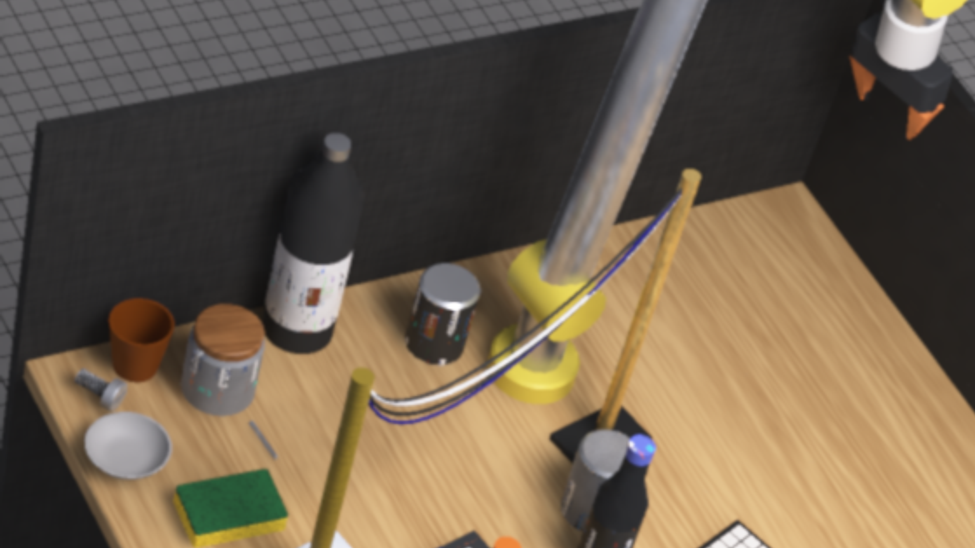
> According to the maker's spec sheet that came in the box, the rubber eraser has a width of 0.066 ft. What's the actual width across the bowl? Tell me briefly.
The bowl measures 0.3 ft across.
